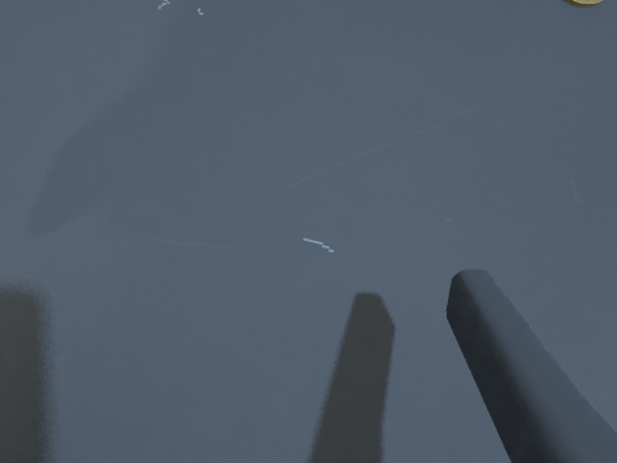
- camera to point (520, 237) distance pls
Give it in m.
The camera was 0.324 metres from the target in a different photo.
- 0.16 m.
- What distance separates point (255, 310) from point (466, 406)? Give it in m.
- 0.054 m.
